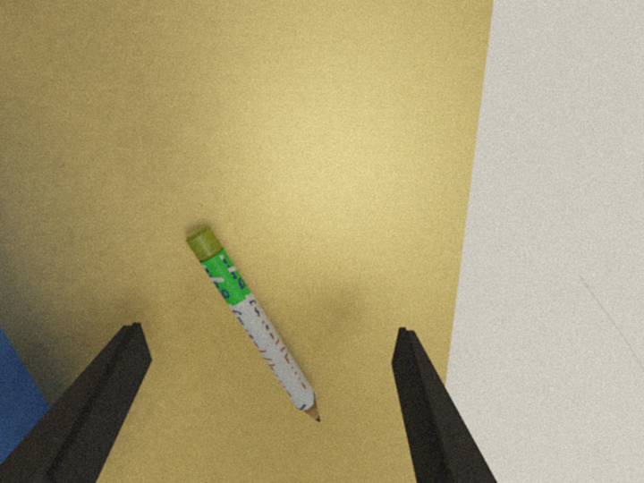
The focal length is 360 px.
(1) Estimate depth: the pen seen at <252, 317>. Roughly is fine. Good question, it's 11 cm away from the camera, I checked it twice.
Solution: 11 cm.
